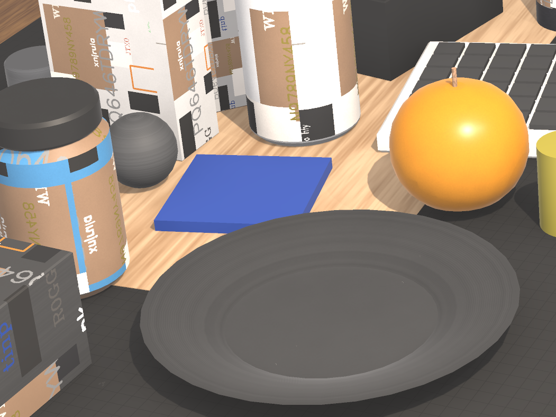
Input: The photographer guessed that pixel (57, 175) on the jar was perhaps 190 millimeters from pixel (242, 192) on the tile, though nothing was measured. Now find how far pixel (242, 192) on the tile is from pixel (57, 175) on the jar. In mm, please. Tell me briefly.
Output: Straight line: 144 millimeters.
